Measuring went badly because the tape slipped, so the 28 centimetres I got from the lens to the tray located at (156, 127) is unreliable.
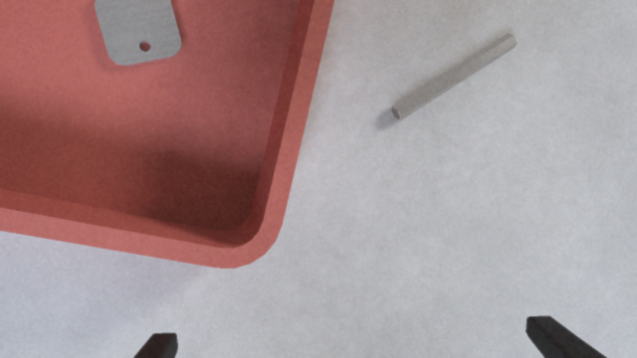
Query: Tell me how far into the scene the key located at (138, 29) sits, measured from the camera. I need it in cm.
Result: 17.3
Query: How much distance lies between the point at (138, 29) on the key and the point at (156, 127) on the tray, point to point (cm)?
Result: 3.7
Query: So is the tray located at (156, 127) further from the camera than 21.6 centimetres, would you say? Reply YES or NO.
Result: NO
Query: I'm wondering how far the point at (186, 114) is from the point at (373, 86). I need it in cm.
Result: 8
